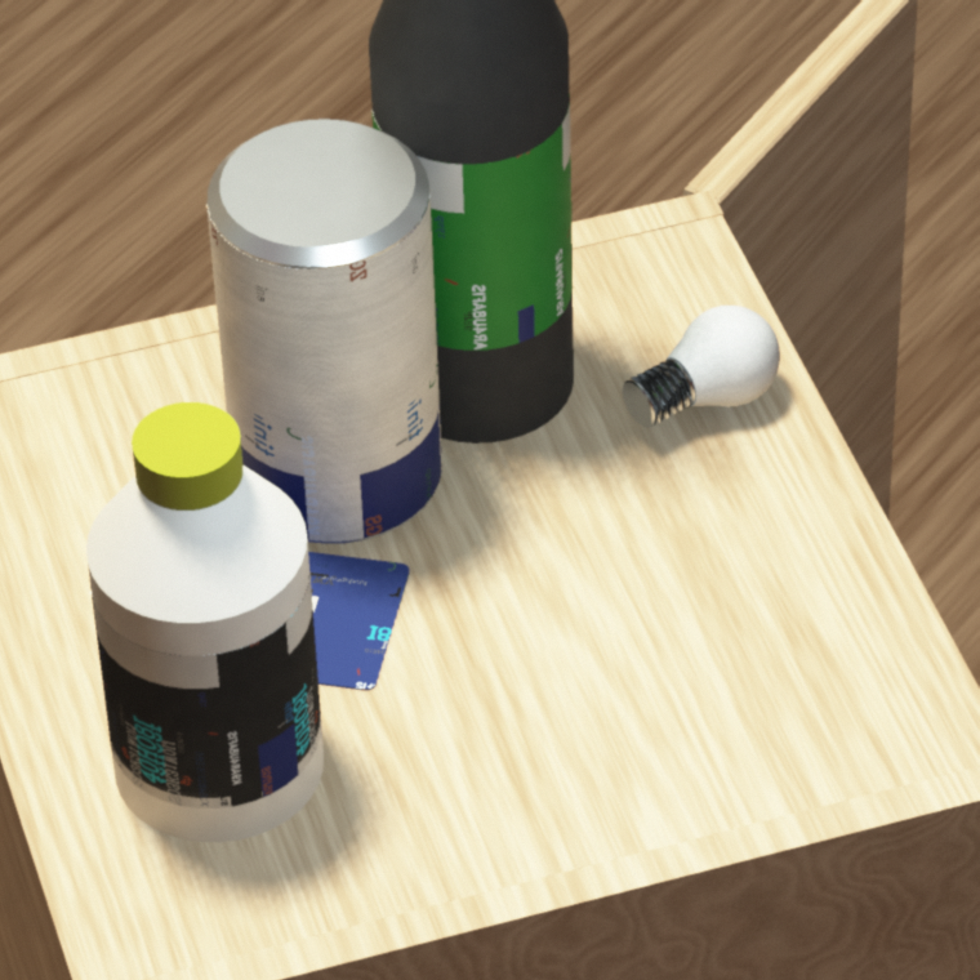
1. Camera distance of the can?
4.3 ft.
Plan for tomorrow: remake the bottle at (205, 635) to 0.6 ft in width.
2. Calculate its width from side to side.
0.2 ft.
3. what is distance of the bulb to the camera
4.6 ft.
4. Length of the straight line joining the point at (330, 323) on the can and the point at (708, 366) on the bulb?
0.5 ft.
